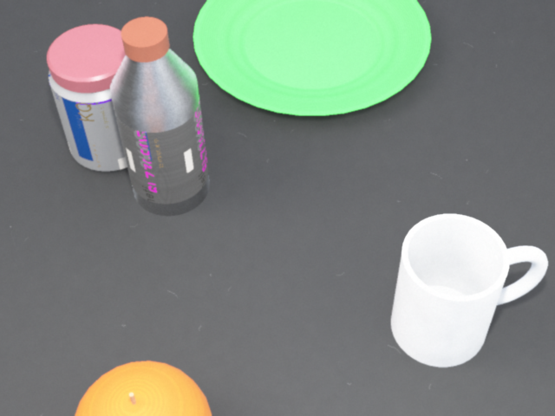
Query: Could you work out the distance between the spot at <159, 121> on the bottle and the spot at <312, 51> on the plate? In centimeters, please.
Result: about 23.5 cm
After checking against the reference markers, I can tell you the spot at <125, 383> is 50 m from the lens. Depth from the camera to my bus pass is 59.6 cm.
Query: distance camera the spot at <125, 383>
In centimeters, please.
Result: 50 m can't be right. It looks like about 49.6 cm.
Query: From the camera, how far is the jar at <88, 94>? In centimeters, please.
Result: about 62.8 cm
